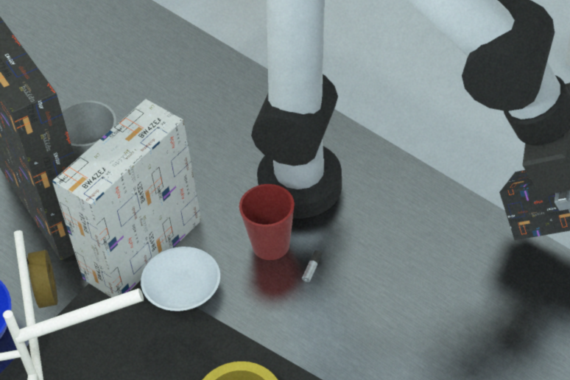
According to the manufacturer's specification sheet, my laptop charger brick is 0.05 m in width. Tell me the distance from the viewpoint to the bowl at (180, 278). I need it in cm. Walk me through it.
Actual size ≈ 9.5 cm
Endpoints: (141, 278), (219, 278)
Size in the image = 219 - 141 = 78 px
Focal length ≈ 1250 px
Distance from the camera = focal length * actual size / size in the image = 1250 * 9.5 / 78 = 152.2 cm
